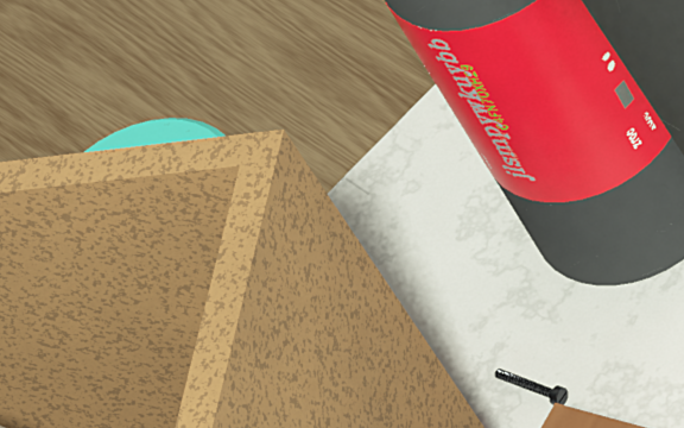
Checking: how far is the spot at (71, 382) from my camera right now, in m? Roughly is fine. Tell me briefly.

I'd estimate 1 metre.

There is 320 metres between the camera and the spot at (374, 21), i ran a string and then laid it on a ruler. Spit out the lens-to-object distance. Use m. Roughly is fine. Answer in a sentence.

It looks closer to 2.24 metres, so I'd double-check that 320 metres.

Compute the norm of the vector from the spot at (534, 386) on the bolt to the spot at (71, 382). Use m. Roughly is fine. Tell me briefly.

Looks like 0.13 metres.

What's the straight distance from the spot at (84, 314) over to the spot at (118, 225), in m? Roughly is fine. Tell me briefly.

About 0.04 metres apart.

